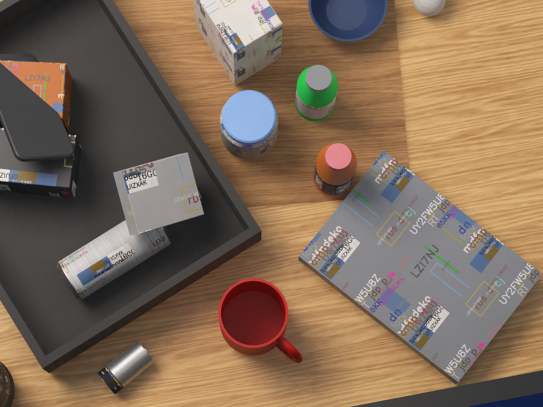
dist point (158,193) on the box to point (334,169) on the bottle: 21 cm.
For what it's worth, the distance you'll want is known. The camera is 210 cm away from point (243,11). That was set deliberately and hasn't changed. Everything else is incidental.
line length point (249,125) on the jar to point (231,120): 2 cm.
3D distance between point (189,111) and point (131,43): 12 cm.
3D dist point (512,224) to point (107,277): 49 cm.
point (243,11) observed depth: 210 cm.
